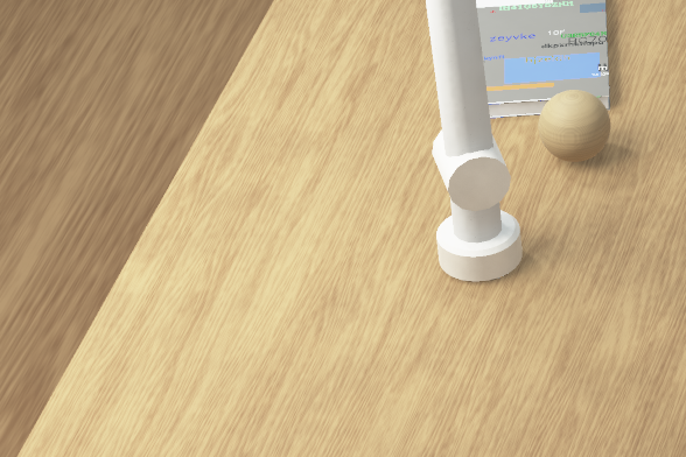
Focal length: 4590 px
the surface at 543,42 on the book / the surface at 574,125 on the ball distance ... 20 centimeters
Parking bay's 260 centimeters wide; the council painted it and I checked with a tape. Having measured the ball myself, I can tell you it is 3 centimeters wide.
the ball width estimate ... 3 centimeters
